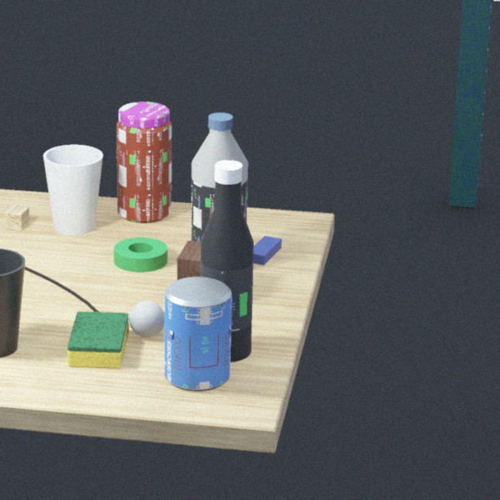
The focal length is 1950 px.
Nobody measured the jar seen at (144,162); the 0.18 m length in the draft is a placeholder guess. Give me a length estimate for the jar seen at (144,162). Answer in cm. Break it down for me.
Depth ~ 258.4 cm
Opposite edges: (144, 101), (144, 223)
Span in the image = 223 - 101 = 122 px
Actual span = depth * span in the image / focal length = 258.4 * 122 / 1950 = 16.2 cm
